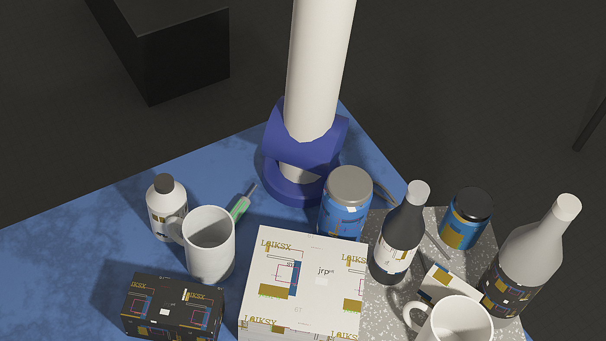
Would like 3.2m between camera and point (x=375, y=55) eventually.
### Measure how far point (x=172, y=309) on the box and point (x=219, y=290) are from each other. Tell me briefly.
The vector from point (x=172, y=309) on the box to point (x=219, y=290) has a length of 0.07m.

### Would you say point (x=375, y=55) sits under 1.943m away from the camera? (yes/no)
No

